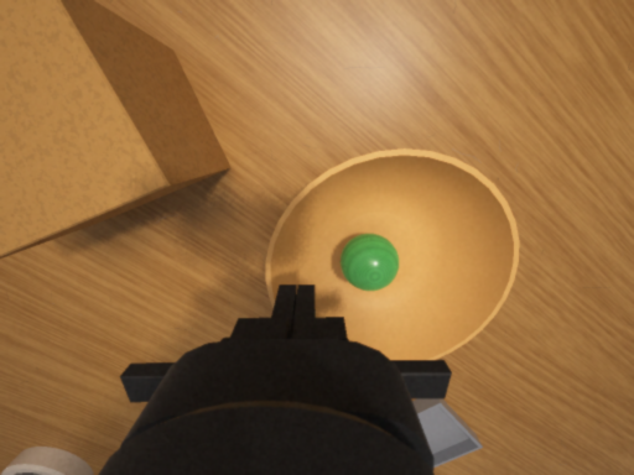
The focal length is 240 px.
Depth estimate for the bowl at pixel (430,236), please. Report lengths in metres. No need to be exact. 0.18 meters
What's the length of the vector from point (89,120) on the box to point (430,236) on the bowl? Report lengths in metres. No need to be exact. 0.2 meters
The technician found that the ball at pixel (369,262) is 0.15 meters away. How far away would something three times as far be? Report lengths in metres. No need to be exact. 0.45 meters
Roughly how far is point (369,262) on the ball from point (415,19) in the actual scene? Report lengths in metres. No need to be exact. 0.14 meters
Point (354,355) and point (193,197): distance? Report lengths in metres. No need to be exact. 0.16 meters
